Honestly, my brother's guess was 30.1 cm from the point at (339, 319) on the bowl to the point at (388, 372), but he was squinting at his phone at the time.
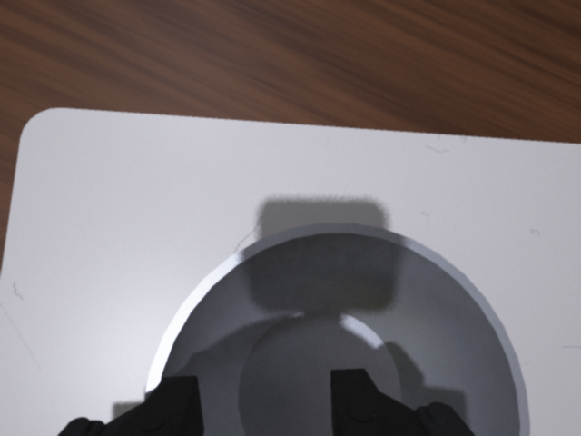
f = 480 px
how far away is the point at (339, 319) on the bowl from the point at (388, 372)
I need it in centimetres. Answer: 2.5 cm.
